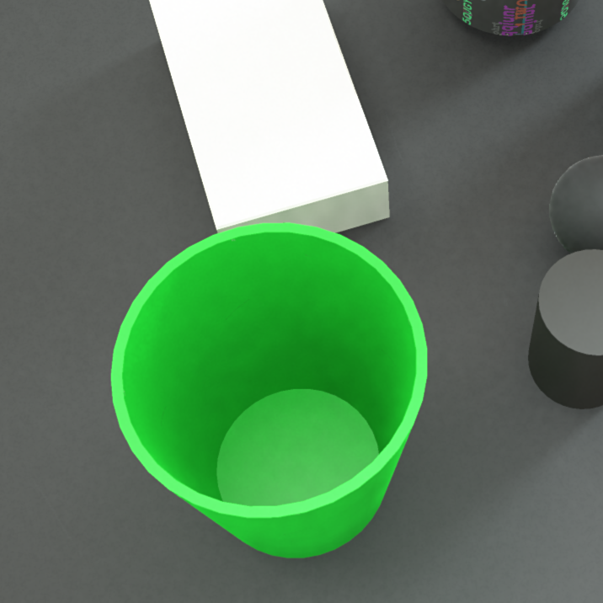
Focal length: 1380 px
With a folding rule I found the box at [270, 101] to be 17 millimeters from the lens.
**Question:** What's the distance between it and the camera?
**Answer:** About 506 millimeters, going by the photo. Is 17 millimeters a typo?

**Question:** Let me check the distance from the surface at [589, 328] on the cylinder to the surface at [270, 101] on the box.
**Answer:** 149 millimeters.

